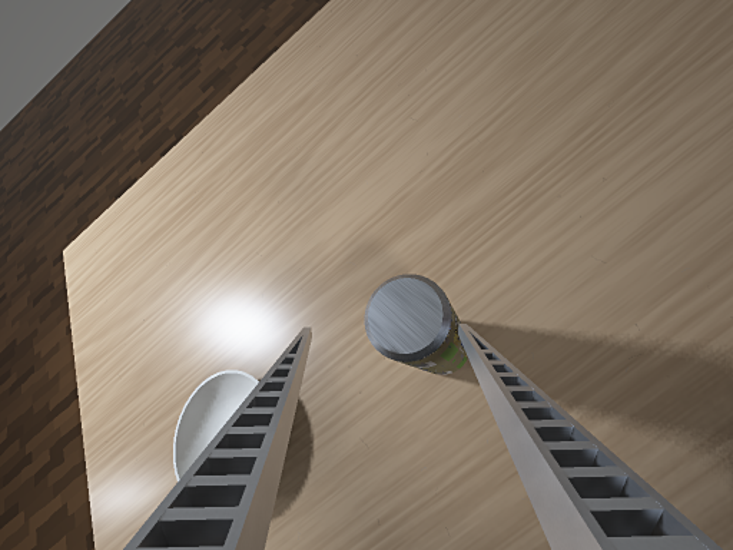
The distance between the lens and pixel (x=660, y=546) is 71 mm.
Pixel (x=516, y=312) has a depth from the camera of 289 mm.
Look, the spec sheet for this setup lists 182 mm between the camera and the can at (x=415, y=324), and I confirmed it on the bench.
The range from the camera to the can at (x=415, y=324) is 182 mm.
